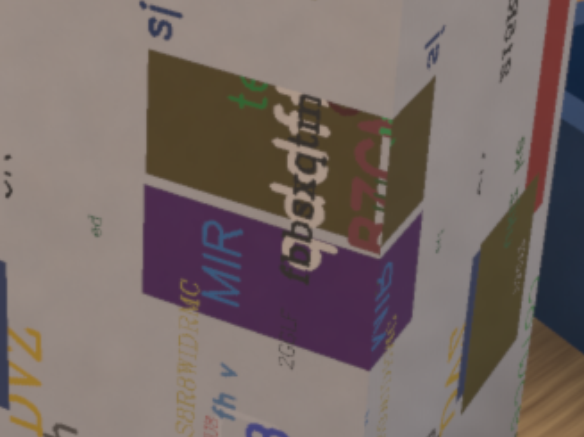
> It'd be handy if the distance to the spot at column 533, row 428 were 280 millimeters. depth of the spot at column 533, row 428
It's roughly 392 millimeters from the lens.
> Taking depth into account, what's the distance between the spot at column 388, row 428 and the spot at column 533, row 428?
I'd say 134 millimeters.
